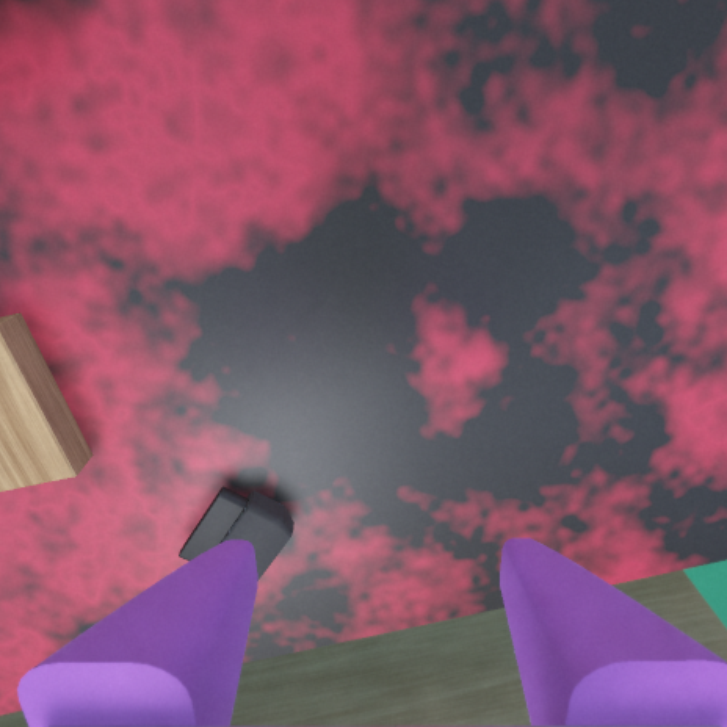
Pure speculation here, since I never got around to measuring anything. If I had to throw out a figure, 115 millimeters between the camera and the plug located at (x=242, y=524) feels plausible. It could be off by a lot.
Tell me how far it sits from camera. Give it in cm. 17.3 cm
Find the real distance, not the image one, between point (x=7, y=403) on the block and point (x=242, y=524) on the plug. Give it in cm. 7.4 cm
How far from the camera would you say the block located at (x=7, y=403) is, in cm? 15.2 cm
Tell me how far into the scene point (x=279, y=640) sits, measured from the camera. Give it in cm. 20.7 cm
